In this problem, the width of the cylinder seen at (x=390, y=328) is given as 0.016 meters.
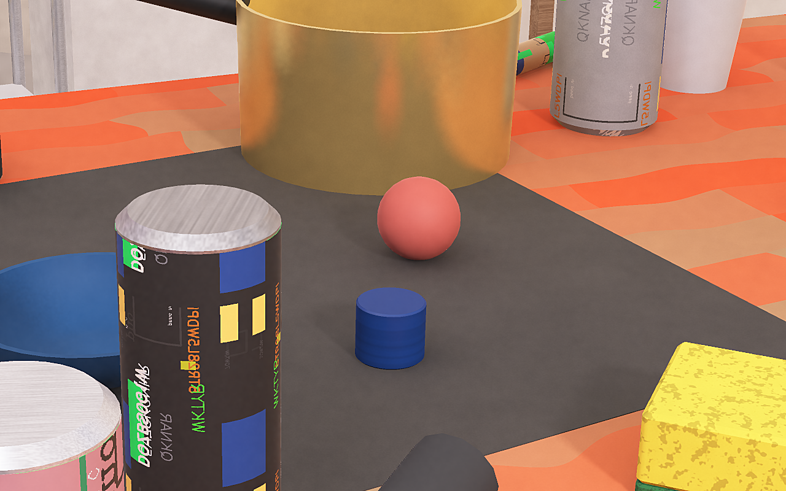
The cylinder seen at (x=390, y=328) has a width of 0.016 meters.
